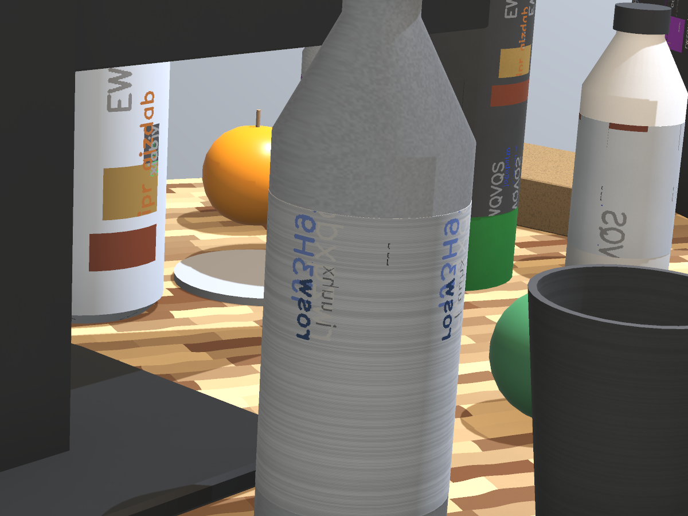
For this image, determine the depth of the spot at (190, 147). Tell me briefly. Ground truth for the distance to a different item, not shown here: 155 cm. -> Measured from the camera, the spot at (190, 147) is 399 cm away.
